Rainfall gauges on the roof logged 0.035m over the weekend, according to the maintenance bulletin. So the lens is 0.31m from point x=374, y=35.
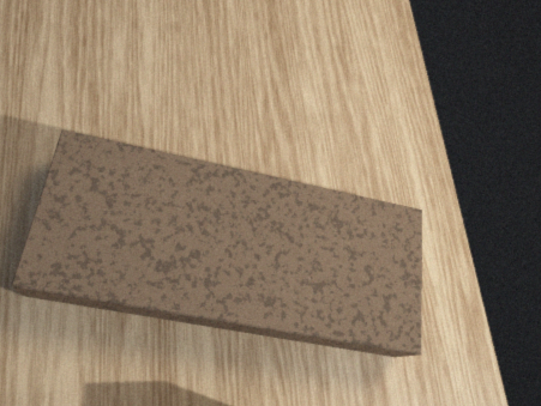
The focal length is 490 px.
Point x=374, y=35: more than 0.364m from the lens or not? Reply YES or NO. NO
